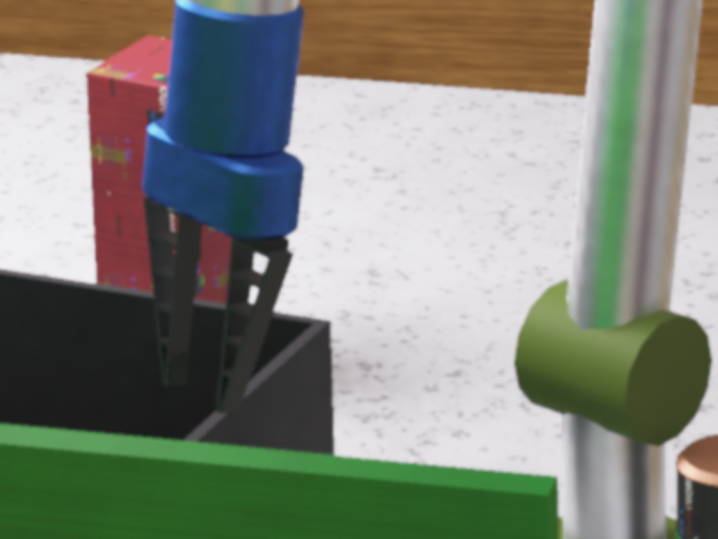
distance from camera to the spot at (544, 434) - 10.9 ft
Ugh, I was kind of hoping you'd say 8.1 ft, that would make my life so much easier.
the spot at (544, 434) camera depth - 10.9 ft
